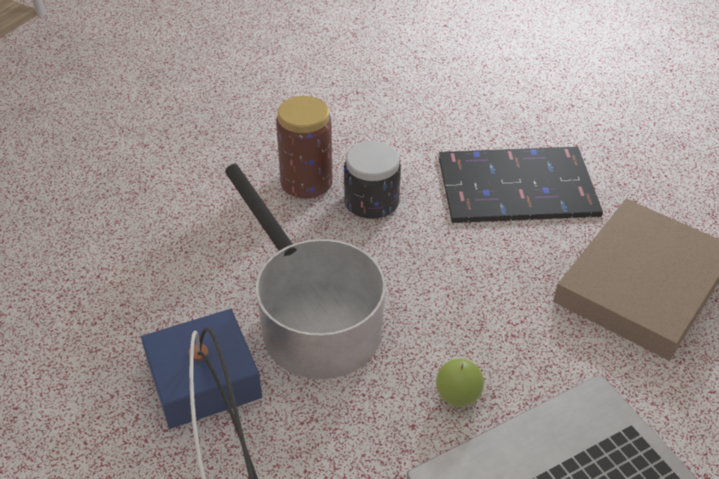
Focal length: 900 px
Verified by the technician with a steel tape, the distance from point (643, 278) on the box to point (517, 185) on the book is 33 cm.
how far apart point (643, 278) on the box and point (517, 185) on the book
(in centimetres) 33 cm.
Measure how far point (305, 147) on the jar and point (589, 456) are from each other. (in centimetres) 73.1 cm.
